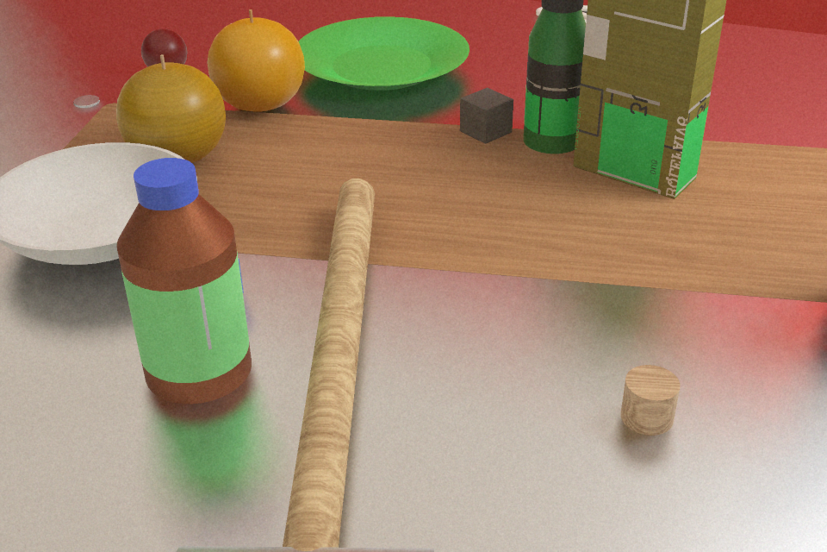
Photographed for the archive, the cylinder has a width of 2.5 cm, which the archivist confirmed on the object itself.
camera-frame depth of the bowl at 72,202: 67 cm
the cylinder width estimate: 2.5 cm
